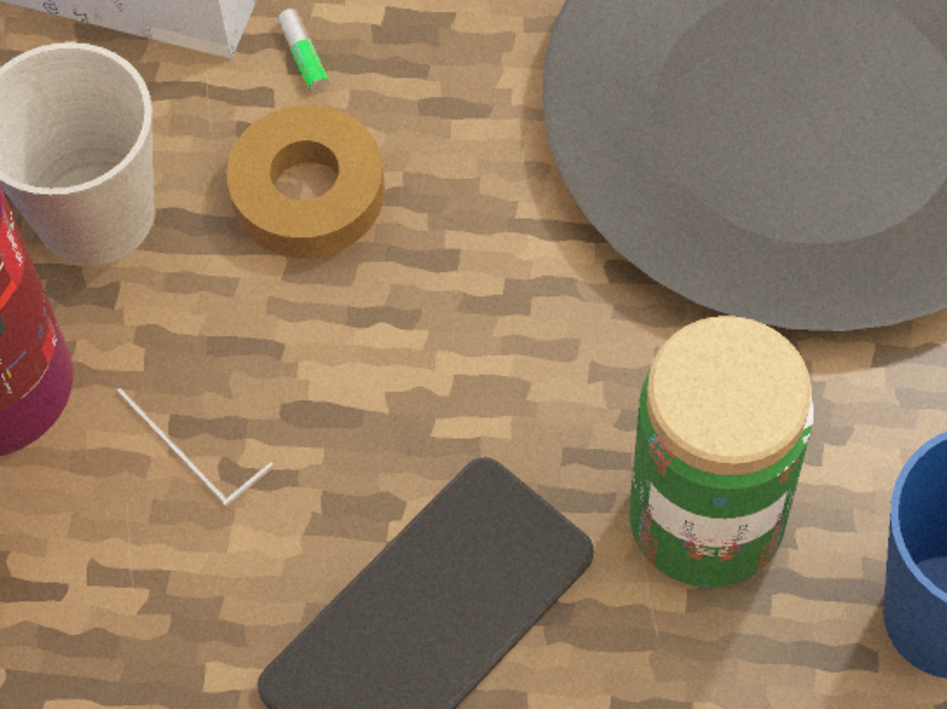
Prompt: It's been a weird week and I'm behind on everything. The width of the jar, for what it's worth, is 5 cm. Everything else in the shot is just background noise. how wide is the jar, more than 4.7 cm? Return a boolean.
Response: true

